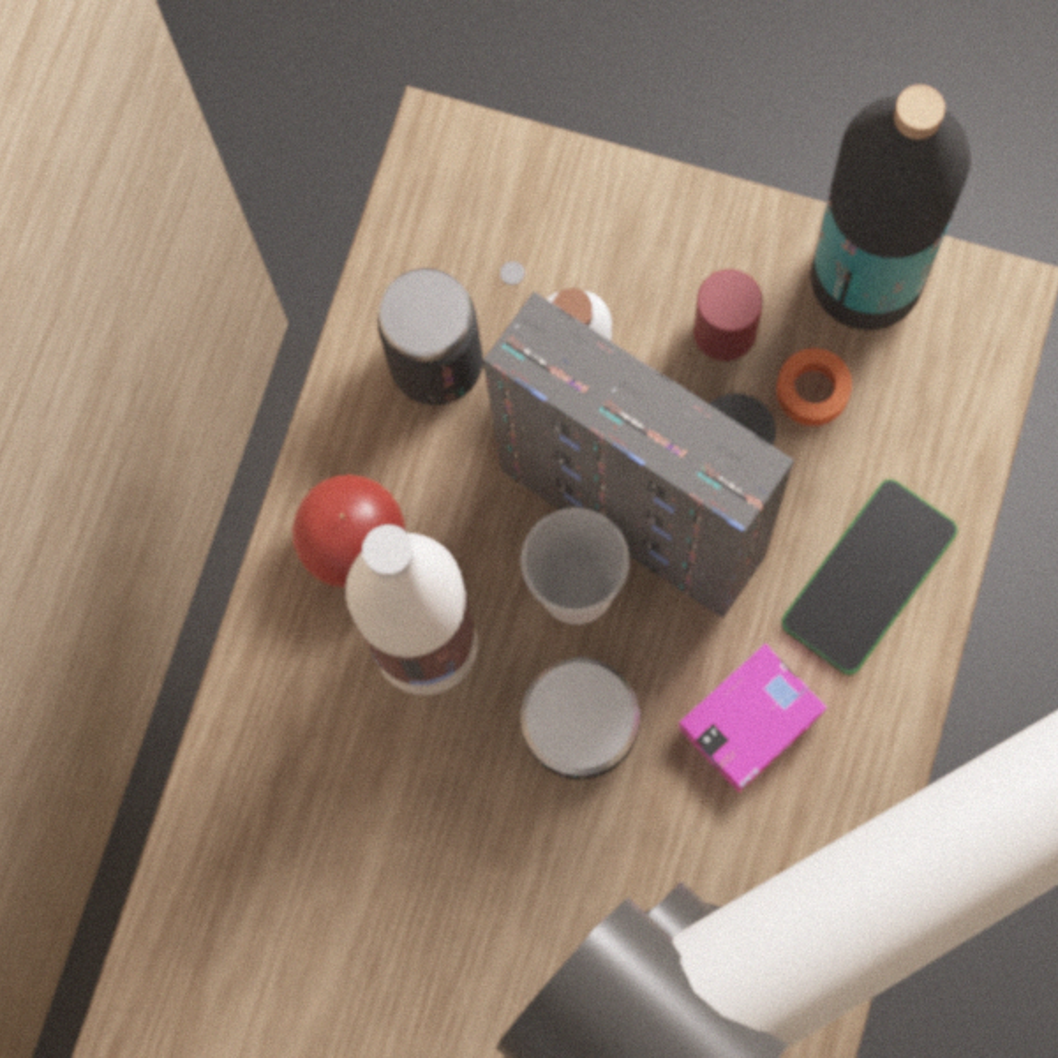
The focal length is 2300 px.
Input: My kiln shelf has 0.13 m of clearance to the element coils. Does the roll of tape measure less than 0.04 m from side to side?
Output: Nope.
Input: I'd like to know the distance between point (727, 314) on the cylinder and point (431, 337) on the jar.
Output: 0.22 m.
